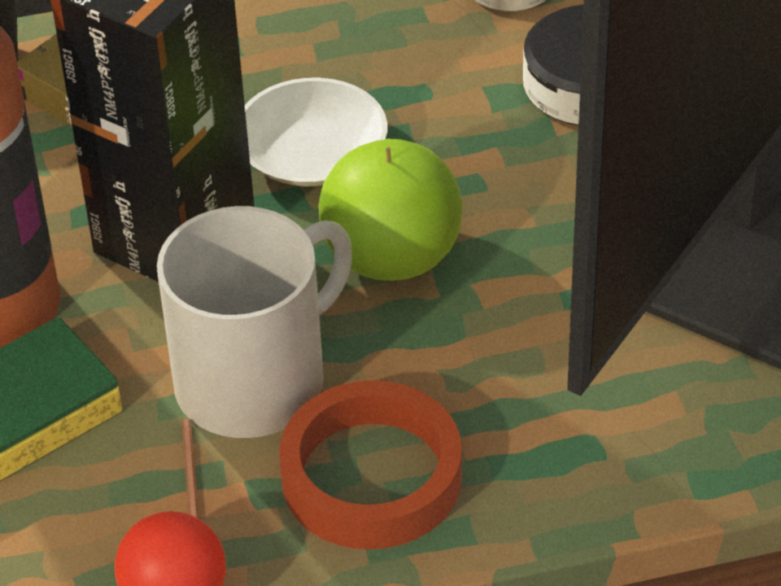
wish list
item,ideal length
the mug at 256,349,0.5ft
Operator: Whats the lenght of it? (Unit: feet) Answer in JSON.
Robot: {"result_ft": 0.4}
